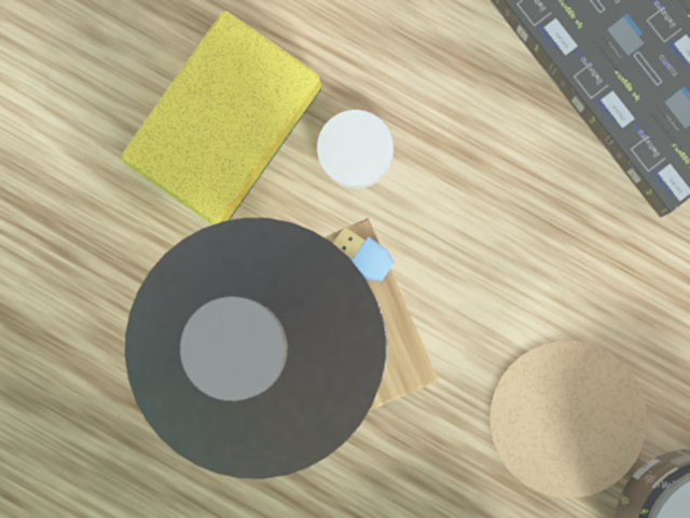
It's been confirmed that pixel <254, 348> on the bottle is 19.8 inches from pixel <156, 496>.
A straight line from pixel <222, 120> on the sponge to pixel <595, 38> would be 8.4 inches long.
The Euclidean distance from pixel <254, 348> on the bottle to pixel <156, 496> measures 19.8 inches.
